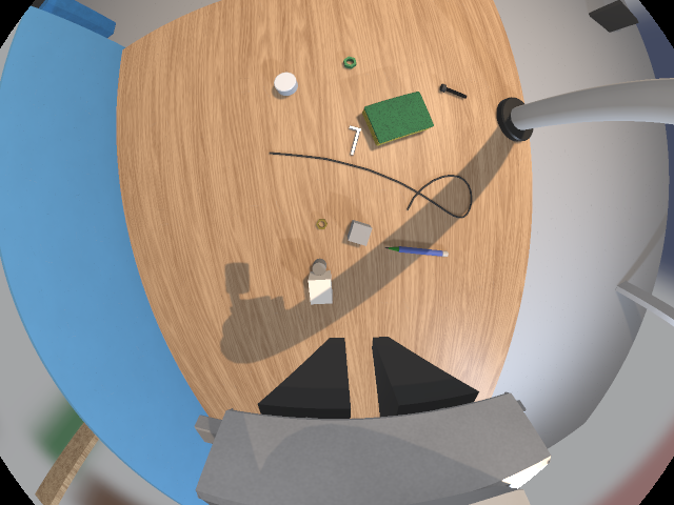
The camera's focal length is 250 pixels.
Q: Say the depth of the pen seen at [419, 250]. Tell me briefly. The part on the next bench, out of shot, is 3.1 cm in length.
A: The depth of the pen seen at [419, 250] is 40.8 cm.
